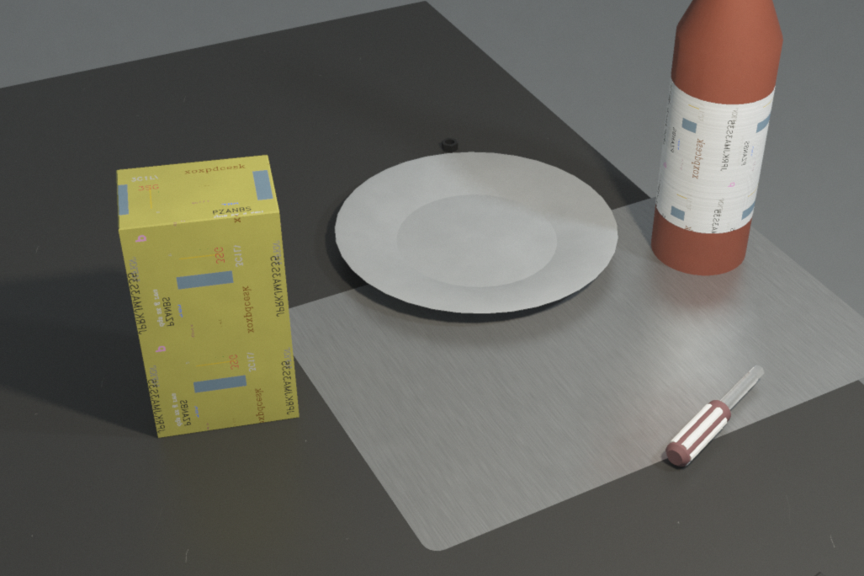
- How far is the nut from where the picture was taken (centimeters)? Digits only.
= 113.7
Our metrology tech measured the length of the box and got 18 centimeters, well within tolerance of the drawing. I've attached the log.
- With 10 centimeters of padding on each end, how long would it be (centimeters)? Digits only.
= 38
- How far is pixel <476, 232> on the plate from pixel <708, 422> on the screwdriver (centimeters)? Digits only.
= 28.7
